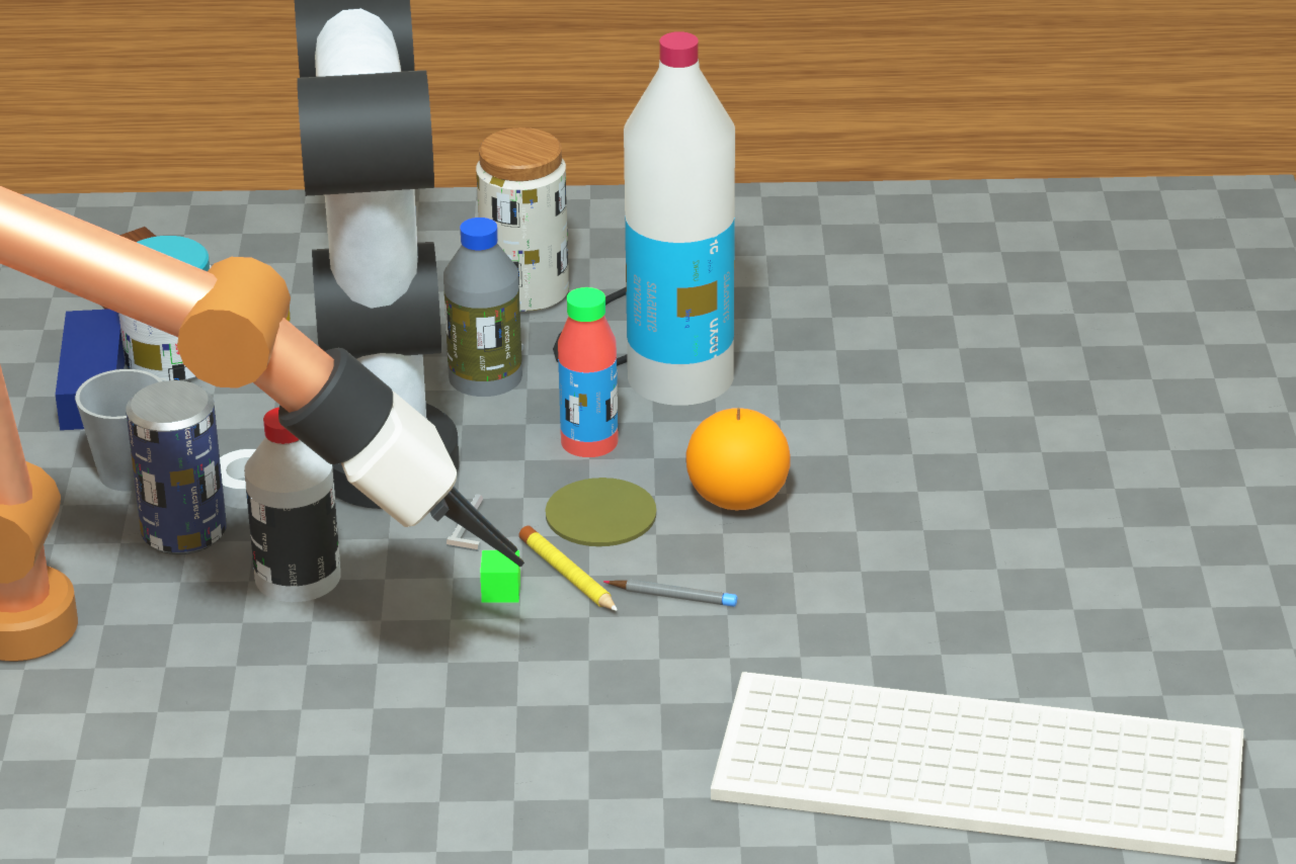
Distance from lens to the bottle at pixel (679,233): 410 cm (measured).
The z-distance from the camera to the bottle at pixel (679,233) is 410 cm.
